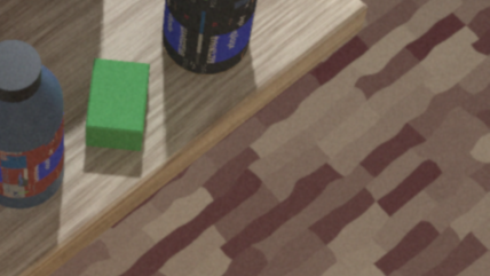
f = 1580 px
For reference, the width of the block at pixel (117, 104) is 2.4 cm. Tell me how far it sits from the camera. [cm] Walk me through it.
Physical size ≈ 2.4 cm (given)
Opposite edges: (89, 101), (145, 107)
Size in pixels = √((145 − 89)² + (107 − 101)²) = 56 px
Distance from the camera = focal length × physical size ÷ size in pixels = 1580 × 2.4 ÷ 56 = 67.7 cm
